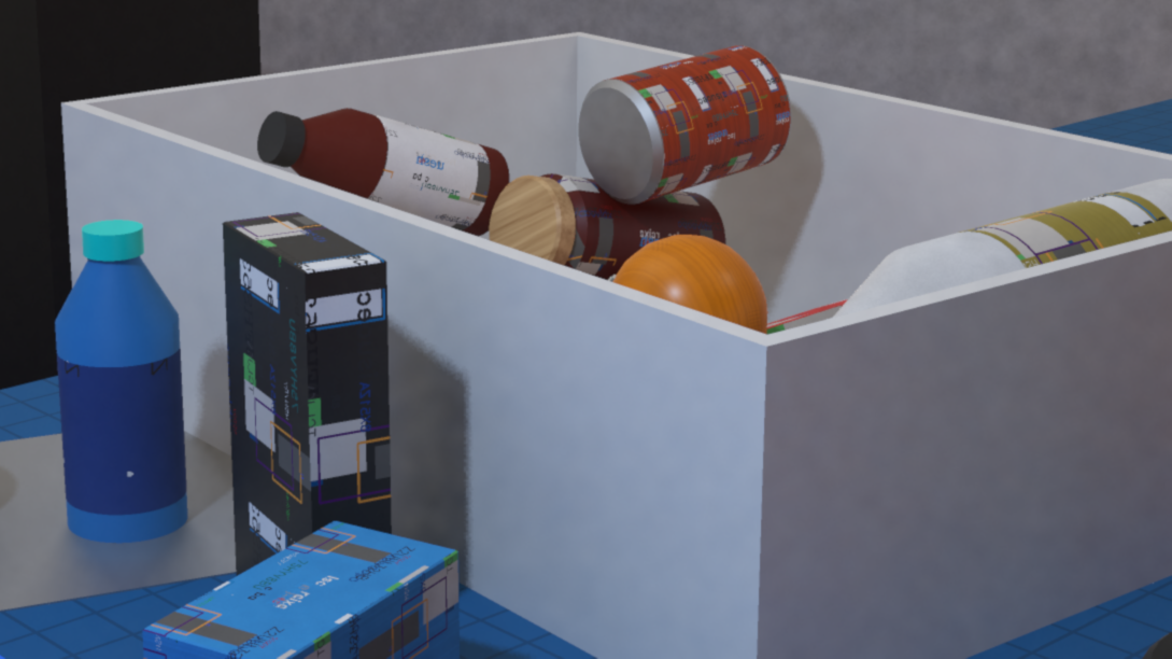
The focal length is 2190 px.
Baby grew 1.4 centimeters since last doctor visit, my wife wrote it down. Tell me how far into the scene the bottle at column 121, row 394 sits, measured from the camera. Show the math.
Real span ~ 5.9 cm
Opposite edges: (59, 384), (180, 378)
Span in pixels = sqrt((180 - 59)**2 + (384 - 378)**2) = 121 px
Distance = focal length * real span / span in pixels = 2190 * 5.9 / 121 = 106.8 cm
